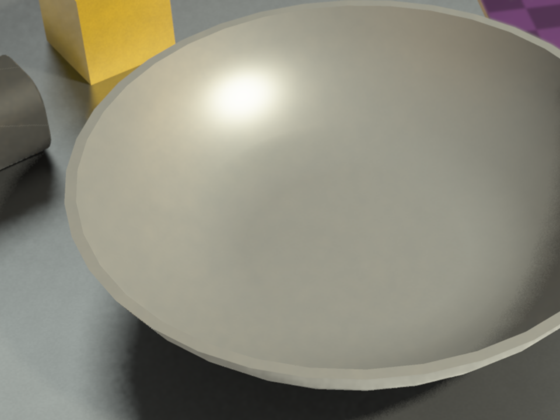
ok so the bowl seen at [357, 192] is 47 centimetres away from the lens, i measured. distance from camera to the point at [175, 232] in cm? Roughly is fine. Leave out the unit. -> 45
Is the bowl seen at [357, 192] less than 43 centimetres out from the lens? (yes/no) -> No
